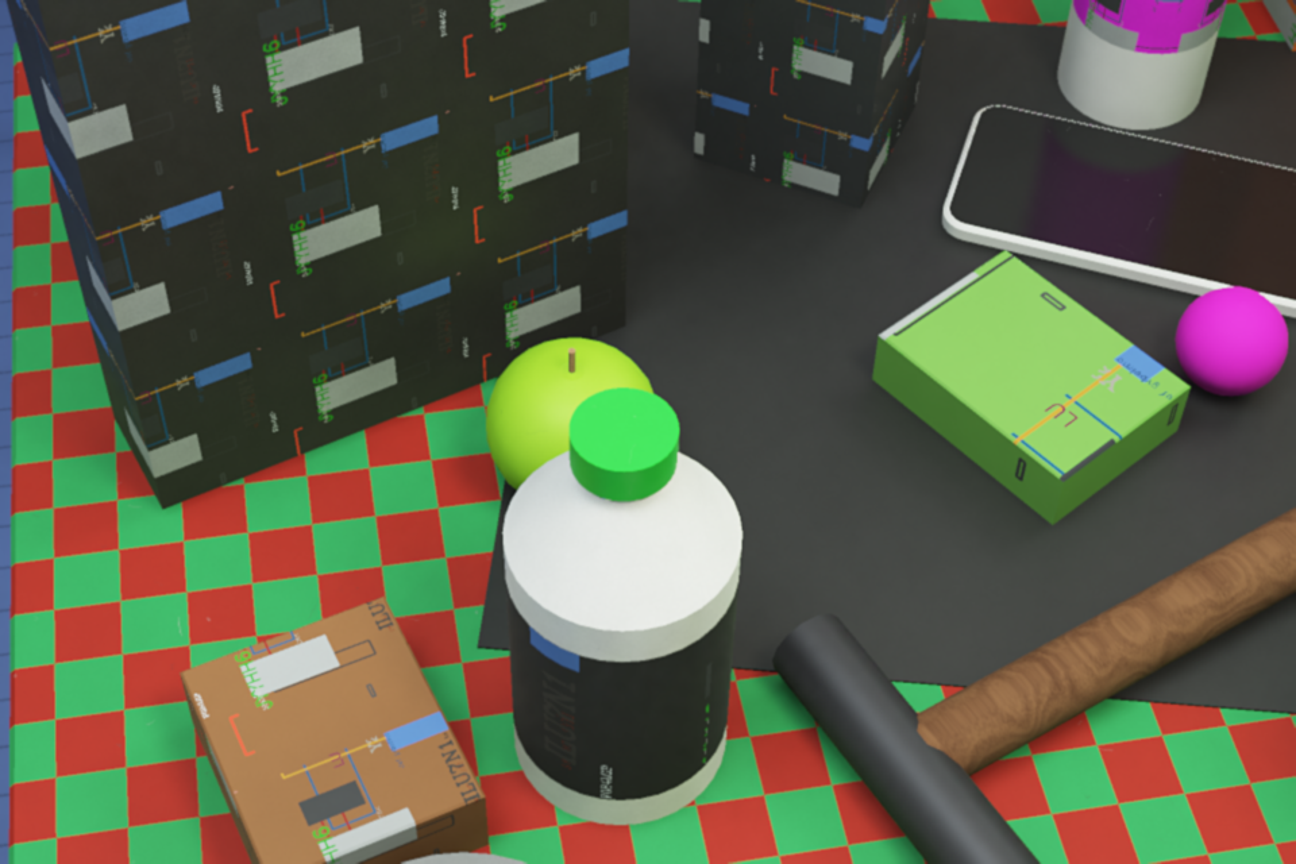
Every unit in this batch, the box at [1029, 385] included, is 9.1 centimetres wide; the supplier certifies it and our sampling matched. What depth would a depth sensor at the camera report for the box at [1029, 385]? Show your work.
Actual size = 9.1 cm (as stated)
Edges: (929, 301), (1131, 464)
Apparent size = sqrt((1131 - 929)^2 + (464 - 301)^2) = 260 px
Focal length ≈ 2210 px
Distance = focal length * actual size / apparent size = 2210 * 9.1 / 260 = 77.3 cm
